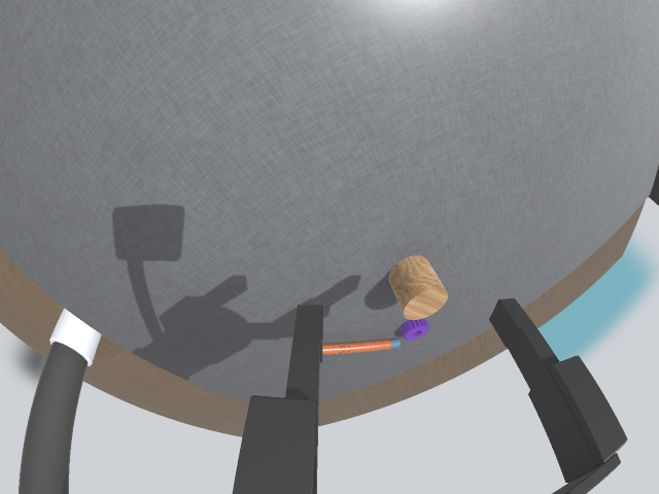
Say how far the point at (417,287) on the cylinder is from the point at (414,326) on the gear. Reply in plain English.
I get 12.2 centimeters.
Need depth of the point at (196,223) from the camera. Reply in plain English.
Maybe 18.6 centimeters.
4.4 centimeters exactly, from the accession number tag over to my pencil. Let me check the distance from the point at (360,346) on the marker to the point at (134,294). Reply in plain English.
It's about 28.8 centimeters.
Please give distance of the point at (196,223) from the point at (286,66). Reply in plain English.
It comes to 13.3 centimeters.
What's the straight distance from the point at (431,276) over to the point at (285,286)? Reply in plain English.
14 centimeters or so.
